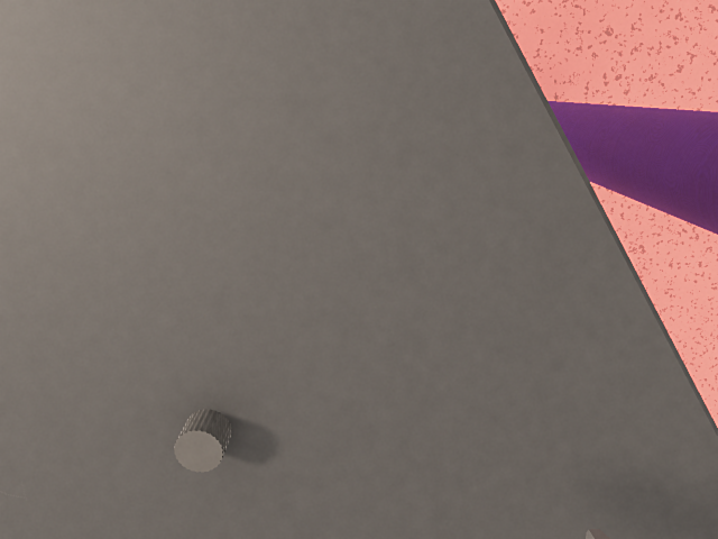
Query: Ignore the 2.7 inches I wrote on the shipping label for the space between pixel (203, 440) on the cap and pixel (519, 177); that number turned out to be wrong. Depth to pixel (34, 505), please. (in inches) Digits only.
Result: 8.7
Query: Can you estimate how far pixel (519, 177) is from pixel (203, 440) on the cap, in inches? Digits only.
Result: 5.4
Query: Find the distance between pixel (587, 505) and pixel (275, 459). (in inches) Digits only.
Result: 4.8
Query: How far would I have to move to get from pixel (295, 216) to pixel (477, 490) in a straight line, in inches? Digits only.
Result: 4.9
